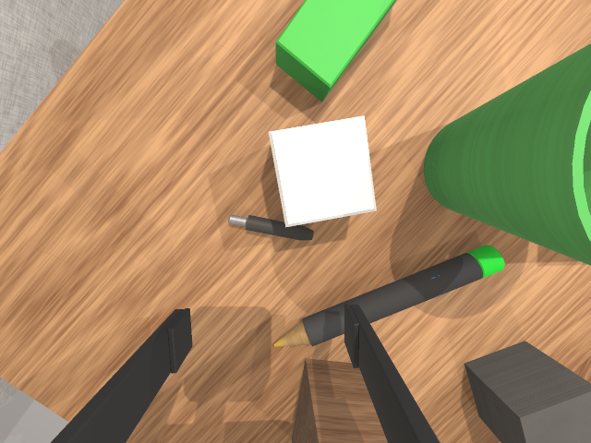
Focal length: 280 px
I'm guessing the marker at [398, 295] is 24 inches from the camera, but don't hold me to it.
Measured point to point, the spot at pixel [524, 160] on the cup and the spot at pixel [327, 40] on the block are 4 inches apart.
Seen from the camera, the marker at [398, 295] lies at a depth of 7 inches.
